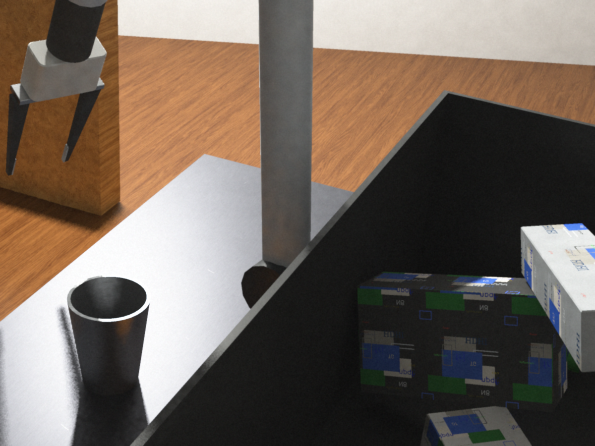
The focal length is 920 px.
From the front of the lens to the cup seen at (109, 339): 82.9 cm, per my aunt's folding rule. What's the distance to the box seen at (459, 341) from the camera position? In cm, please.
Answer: 78.8 cm.
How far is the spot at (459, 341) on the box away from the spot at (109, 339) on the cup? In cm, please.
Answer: 31.1 cm.
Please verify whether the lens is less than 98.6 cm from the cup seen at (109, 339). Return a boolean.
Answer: True
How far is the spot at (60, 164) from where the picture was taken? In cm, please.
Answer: 258.5 cm.
